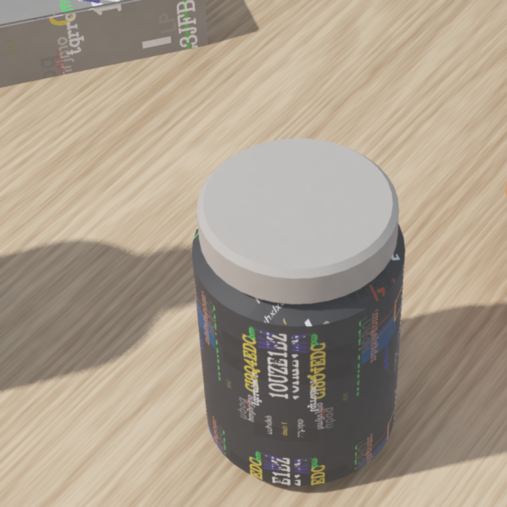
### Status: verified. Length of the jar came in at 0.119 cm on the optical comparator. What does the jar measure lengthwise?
Roughly 0.119 m. The 0.119 cm figure must have the wrong number or unit.

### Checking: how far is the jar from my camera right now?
0.425 m

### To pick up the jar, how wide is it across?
0.065 m

